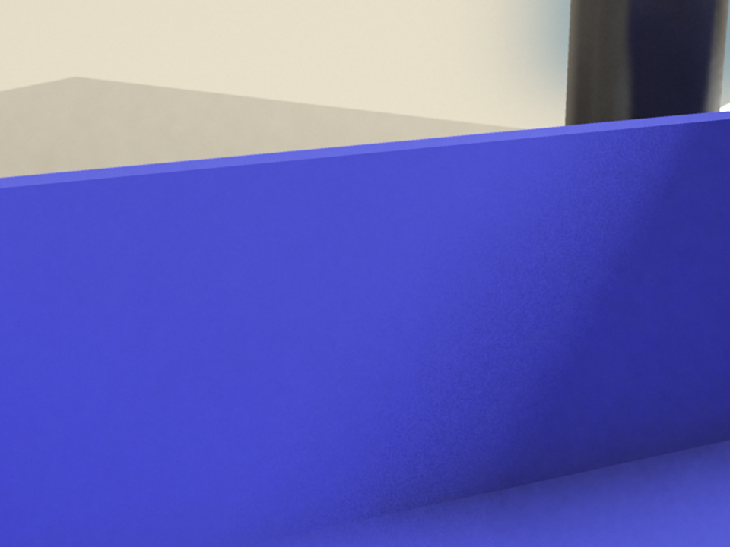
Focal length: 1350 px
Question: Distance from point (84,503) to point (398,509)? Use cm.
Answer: 6.2 cm

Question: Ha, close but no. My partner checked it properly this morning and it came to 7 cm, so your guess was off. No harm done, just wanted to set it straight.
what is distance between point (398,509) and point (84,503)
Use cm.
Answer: 7 cm

